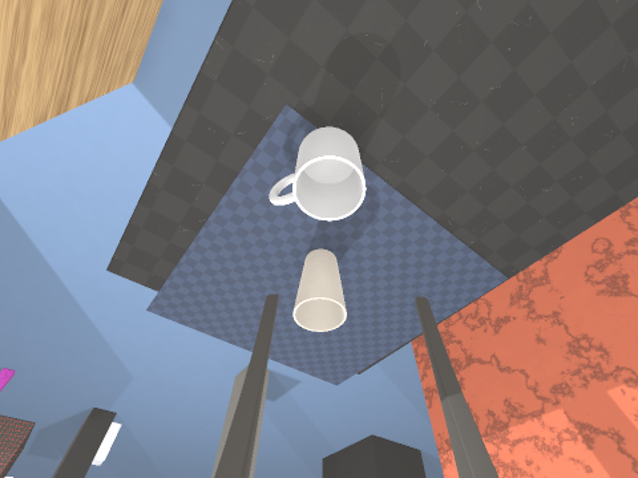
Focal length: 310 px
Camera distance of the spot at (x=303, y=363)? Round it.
67 cm.

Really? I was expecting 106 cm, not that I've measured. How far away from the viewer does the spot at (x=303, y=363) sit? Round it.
67 cm.

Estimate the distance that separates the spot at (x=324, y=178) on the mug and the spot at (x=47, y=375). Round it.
243 cm.

